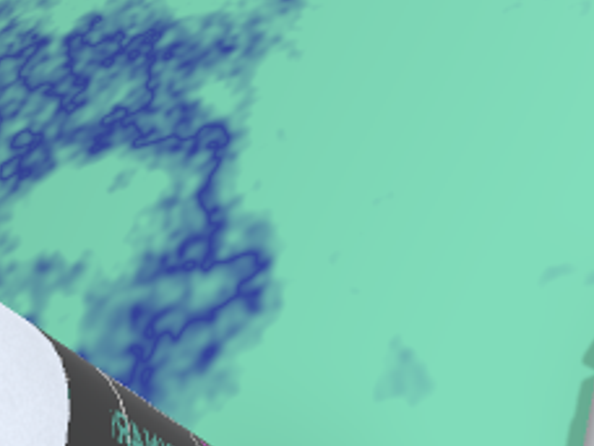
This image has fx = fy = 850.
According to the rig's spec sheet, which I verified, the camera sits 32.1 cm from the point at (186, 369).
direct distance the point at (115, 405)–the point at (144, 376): 14.6 cm.
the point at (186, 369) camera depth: 32.1 cm.
